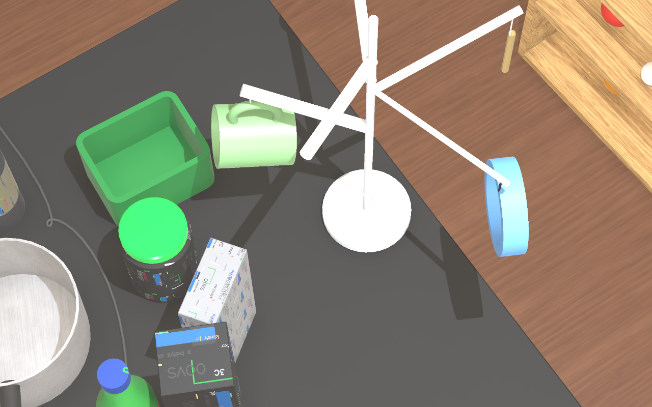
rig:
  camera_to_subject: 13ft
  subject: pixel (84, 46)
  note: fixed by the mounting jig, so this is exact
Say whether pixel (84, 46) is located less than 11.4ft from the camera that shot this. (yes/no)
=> No
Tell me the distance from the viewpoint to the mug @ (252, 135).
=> ~6.9ft
